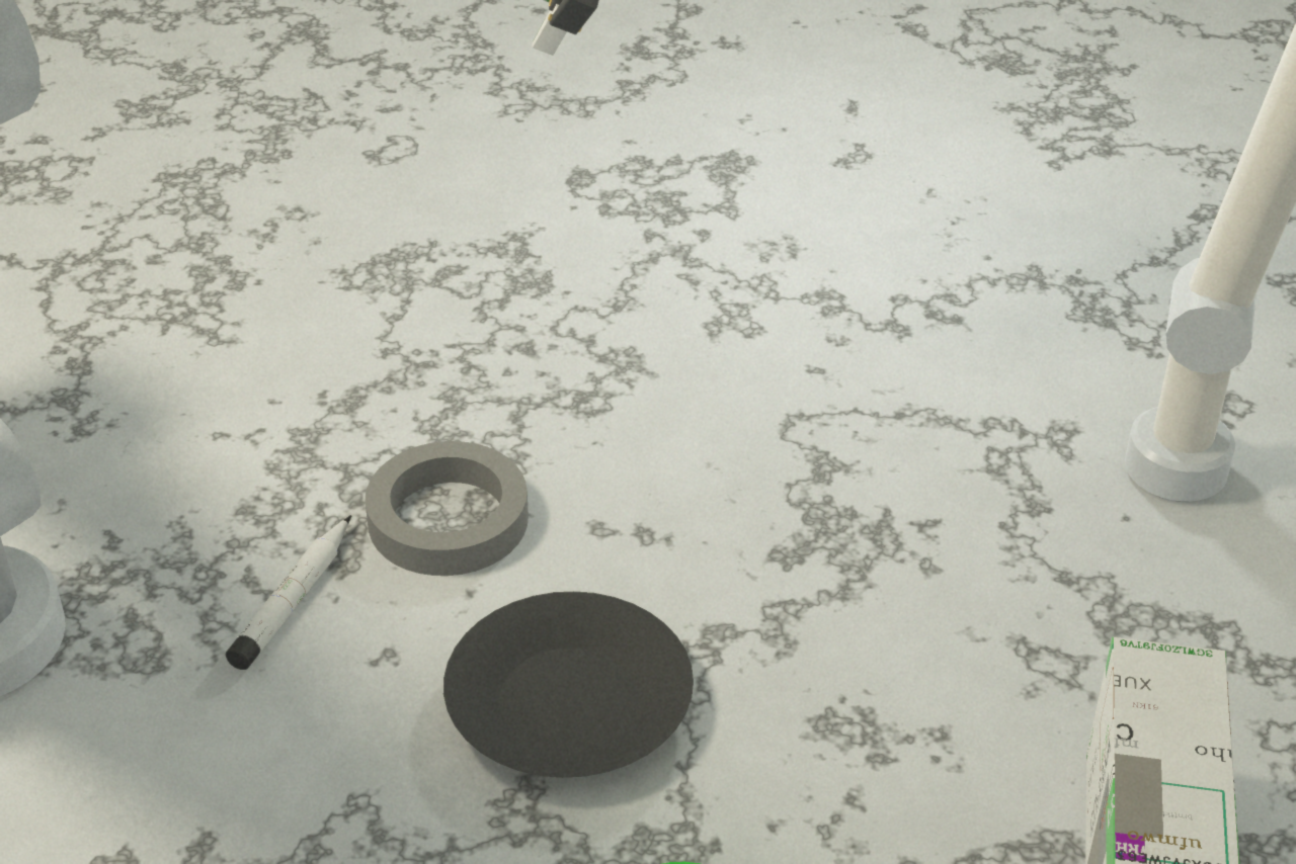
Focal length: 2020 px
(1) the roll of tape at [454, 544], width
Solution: 0.11 meters
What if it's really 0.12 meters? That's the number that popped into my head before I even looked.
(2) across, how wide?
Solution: 0.11 meters
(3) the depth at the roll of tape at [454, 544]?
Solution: 1.33 meters
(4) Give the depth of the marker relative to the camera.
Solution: 1.31 meters
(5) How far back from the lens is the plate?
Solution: 1.27 meters
